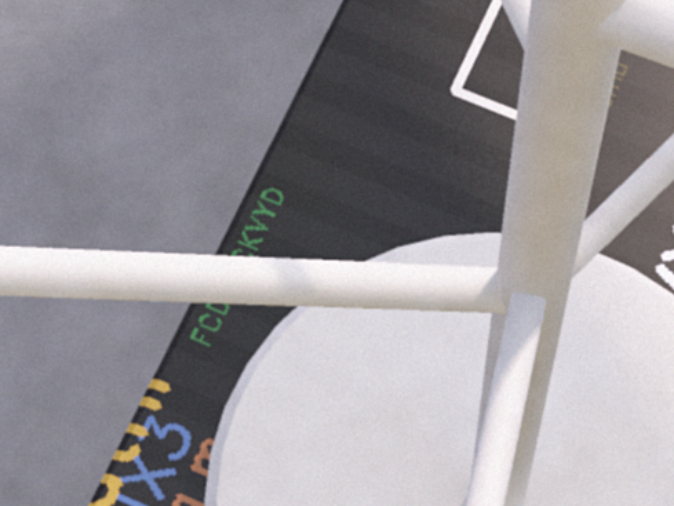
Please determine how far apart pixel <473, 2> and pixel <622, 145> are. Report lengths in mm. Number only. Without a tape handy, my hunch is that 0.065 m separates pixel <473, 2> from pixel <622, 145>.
55
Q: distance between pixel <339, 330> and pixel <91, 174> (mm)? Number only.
909
